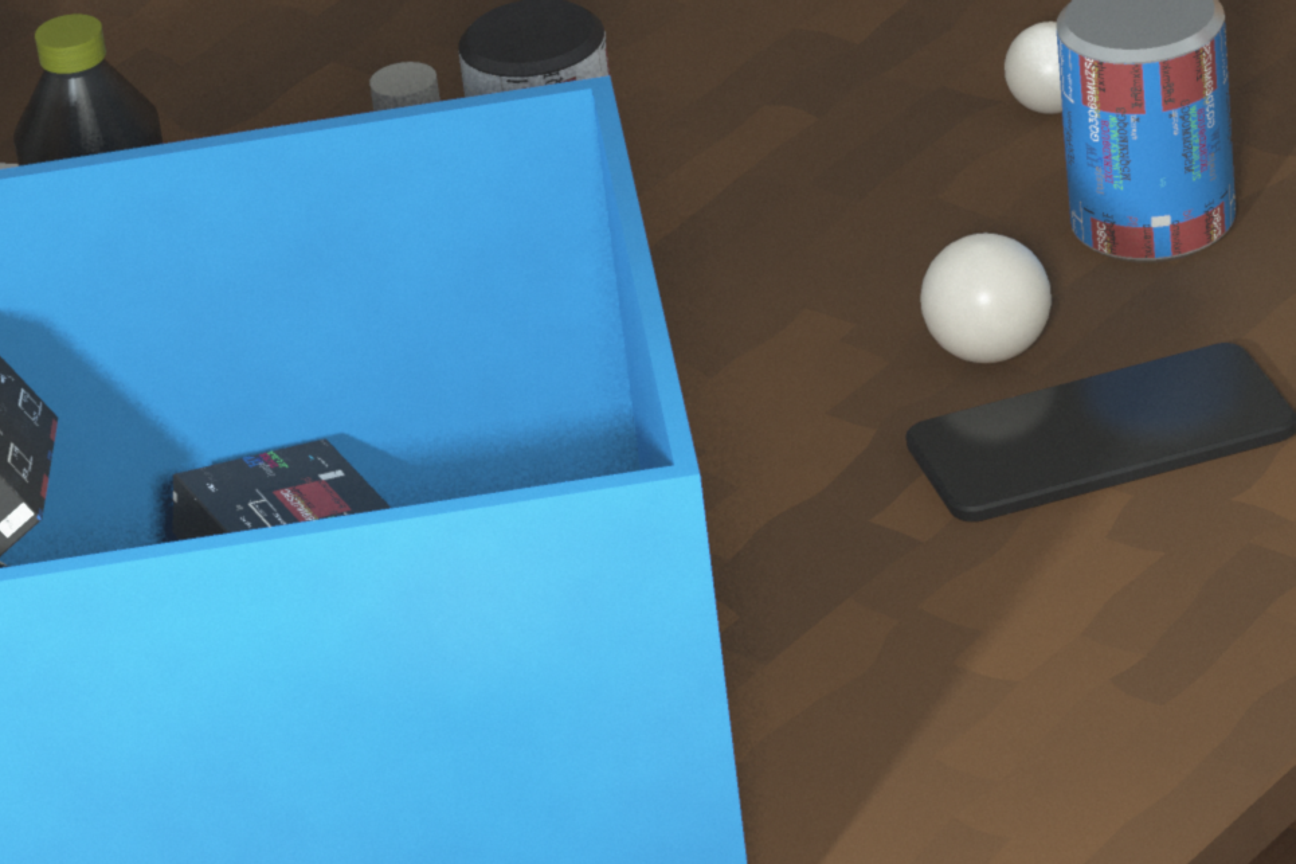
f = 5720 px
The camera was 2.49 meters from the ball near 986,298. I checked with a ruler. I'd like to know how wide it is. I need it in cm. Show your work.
Depth: about 249.0 cm, as given
Opposite edges: (921, 298), (1049, 298)
Size in pixels = 1049 - 921 = 128 px
True size = depth * size in pixels / focal length = 249.0 * 128 / 5720 = 5.6 cm
